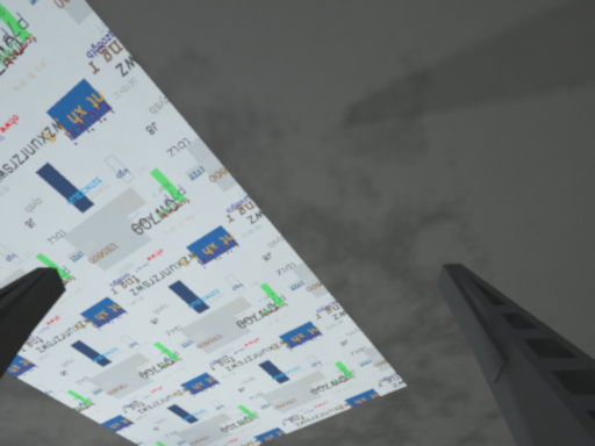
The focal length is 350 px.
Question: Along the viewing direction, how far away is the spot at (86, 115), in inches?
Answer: approximately 5.8 in

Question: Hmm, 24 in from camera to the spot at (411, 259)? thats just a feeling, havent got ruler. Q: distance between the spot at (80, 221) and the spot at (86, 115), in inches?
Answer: approximately 2.2 in

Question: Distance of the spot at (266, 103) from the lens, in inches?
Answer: approximately 5.8 in

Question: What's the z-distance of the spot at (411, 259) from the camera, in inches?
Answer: approximately 7.5 in

